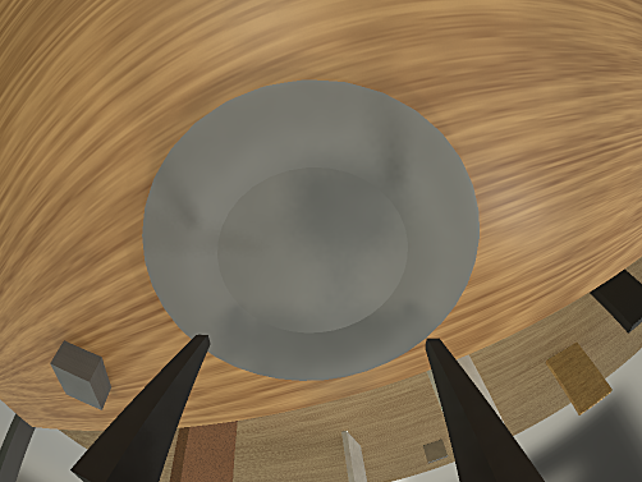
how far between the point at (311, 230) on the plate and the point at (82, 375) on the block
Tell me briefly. roughly 24.8 cm
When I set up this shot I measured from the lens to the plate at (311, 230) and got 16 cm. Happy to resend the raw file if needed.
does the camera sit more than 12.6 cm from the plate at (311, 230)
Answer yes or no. yes
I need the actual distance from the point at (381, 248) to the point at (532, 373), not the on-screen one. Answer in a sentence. It comes to 284.3 cm.
